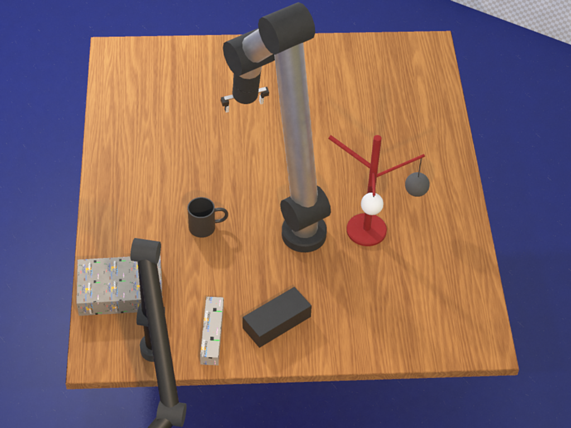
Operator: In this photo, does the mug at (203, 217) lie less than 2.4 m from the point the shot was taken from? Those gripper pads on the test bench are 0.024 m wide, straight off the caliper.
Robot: No
